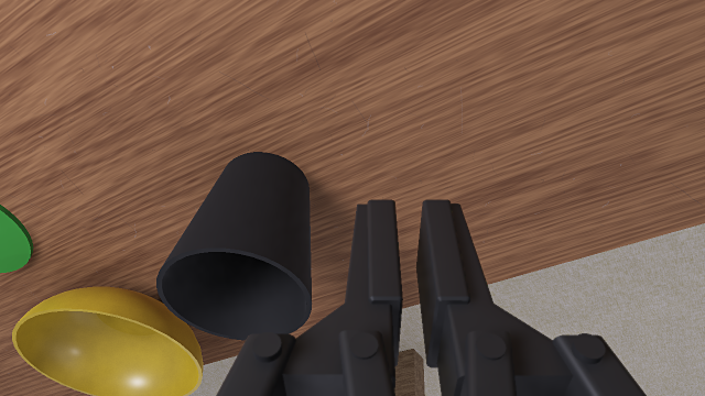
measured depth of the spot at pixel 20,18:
0.276 m
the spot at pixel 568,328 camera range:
1.539 m
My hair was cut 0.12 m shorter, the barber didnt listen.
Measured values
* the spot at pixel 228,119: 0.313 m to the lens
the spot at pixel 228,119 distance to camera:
0.313 m
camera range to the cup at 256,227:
0.269 m
